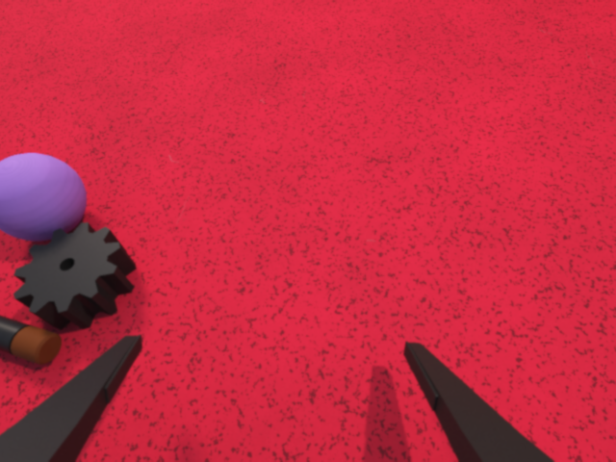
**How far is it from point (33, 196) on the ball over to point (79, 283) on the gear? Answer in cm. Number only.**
4.6

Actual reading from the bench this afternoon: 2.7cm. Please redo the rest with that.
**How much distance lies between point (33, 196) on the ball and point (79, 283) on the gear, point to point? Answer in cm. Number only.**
2.7

